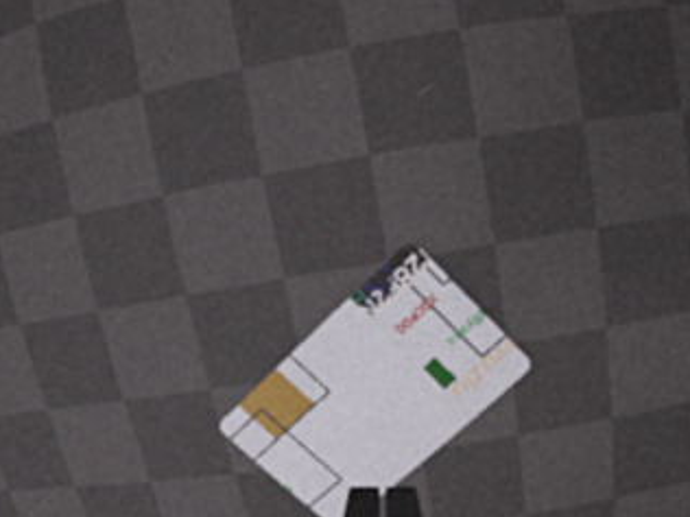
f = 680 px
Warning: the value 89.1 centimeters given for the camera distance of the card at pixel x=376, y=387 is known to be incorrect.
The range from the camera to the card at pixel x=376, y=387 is 20.4 centimeters.
